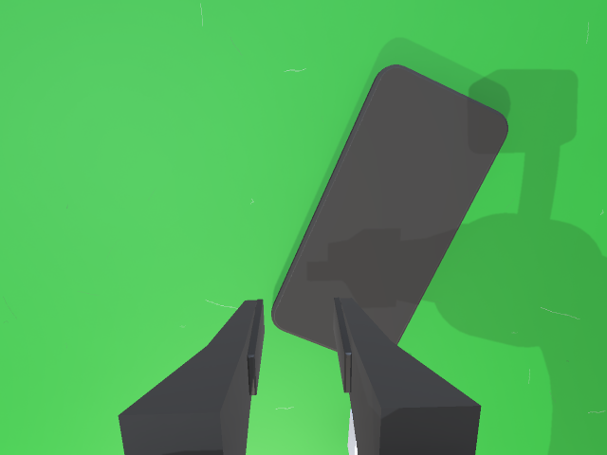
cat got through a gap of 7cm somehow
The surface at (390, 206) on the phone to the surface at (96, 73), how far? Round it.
16cm
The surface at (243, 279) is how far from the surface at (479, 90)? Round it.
16cm
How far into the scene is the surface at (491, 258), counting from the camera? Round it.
24cm
